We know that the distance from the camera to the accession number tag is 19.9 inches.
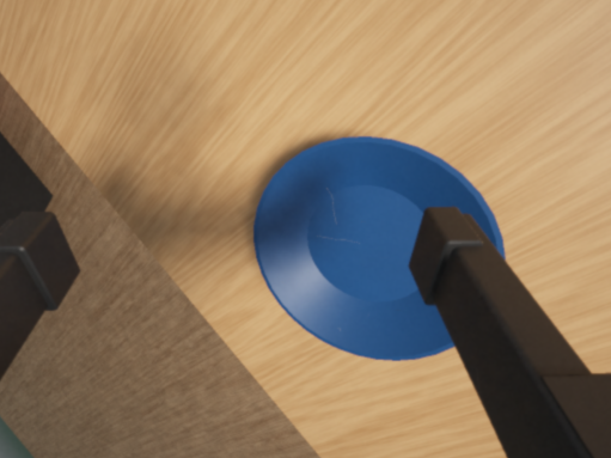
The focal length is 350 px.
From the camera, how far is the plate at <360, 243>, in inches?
8.9 inches
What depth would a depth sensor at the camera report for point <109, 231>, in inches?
66.8 inches
